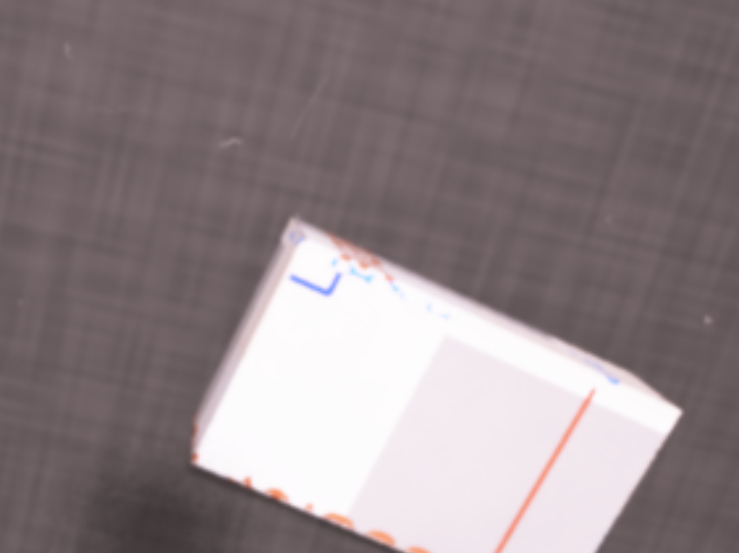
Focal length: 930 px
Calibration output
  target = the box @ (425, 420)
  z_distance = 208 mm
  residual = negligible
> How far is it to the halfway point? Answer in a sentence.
It works out to 104 mm.
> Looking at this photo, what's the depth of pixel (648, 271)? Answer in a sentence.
That's 238 mm.
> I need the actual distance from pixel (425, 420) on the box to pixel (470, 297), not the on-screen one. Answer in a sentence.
I get 38 mm.
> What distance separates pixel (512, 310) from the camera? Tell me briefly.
Depth: 235 mm.
